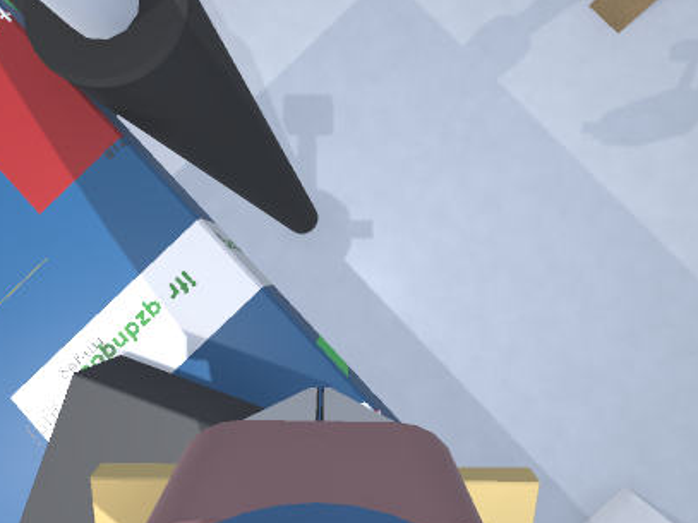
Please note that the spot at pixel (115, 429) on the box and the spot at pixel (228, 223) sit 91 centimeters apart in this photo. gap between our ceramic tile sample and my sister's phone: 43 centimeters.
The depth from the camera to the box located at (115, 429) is 17 centimeters.
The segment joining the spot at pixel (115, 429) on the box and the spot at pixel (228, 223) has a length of 91 centimeters.
